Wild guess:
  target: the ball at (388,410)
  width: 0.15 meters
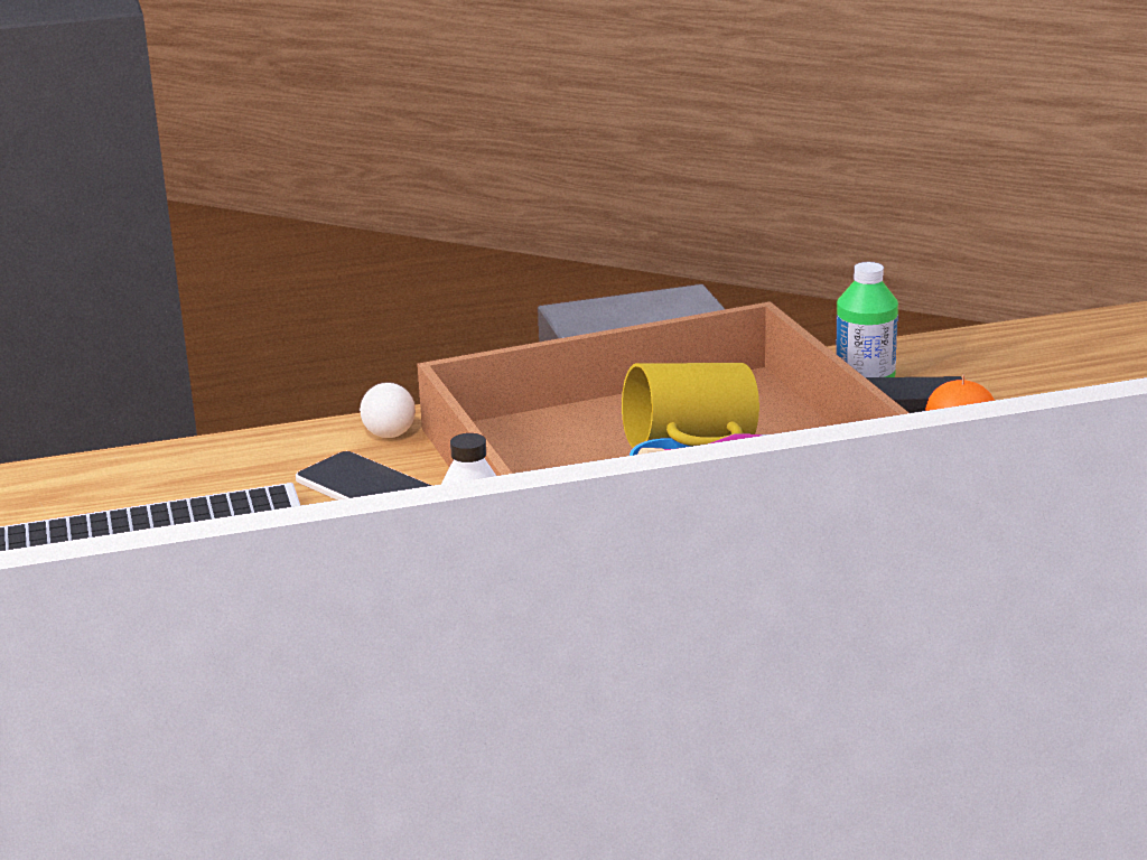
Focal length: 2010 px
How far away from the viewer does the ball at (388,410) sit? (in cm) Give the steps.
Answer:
Physical size ≈ 5.5 cm
Opposite edges: (361, 410), (415, 410)
Apparent size = 415 − 361 = 54 px
Depth = focal length × physical size ÷ apparent size = 2010 × 5.5 ÷ 54 = 204.7 cm
